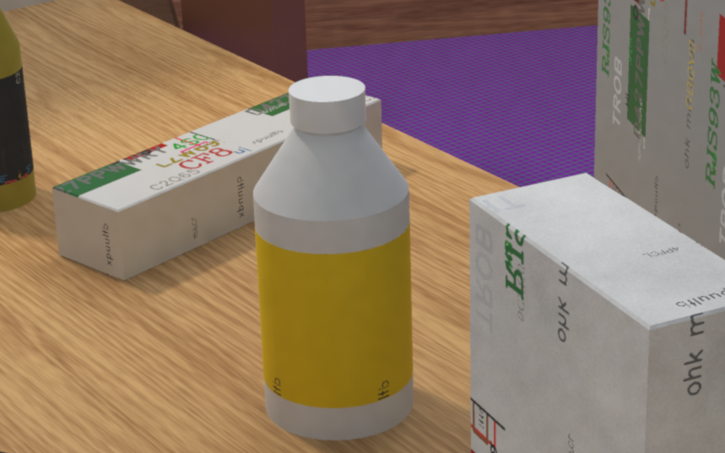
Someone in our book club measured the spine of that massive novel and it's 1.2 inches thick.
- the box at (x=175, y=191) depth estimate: 36.3 inches.
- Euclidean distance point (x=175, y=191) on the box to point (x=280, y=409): 7.2 inches.
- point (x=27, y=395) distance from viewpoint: 31.9 inches.
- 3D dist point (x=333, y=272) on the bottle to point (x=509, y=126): 91.5 inches.
